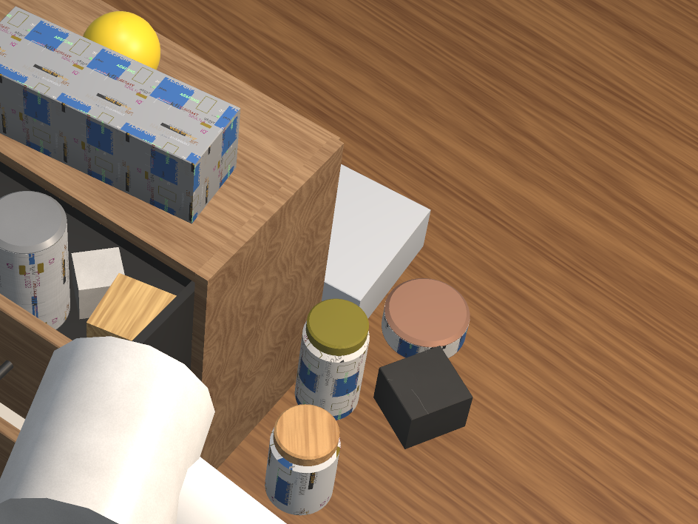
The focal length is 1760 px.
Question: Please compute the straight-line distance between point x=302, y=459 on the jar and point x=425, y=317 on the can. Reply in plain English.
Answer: 9.8 in or so.

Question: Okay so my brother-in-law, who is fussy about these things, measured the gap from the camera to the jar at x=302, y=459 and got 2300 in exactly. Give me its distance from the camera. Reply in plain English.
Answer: Roughly 60.6 in. The 2300 in figure must have the wrong number or unit.

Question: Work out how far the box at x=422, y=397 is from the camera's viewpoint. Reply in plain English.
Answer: Its depth is about 64.9 in.

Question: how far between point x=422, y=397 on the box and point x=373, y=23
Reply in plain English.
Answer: 21.9 in or so.

